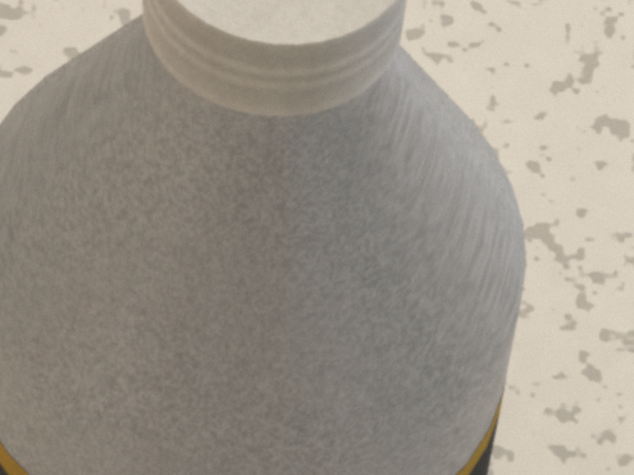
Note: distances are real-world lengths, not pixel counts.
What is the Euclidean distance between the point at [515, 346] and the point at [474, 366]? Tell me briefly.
Just about 16.5 cm.
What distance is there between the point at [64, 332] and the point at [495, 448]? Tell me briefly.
Roughly 17.3 cm in a straight line.
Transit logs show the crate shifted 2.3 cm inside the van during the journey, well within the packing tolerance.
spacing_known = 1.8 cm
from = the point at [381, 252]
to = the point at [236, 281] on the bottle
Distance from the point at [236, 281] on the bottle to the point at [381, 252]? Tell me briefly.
Straight line: 1.8 cm.
